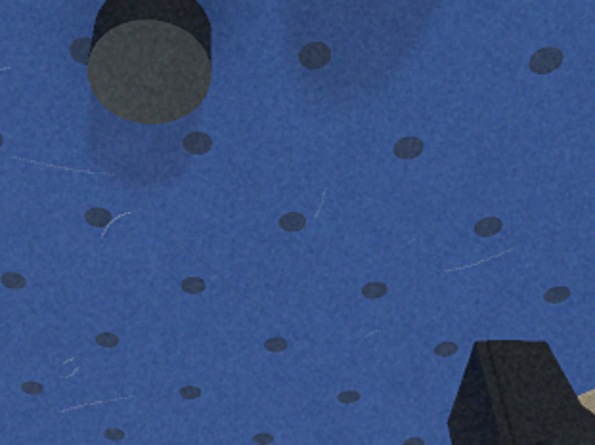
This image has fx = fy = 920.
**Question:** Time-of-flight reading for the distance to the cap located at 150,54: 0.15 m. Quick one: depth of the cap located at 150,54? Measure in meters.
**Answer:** 0.15

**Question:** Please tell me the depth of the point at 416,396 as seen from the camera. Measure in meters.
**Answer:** 0.24

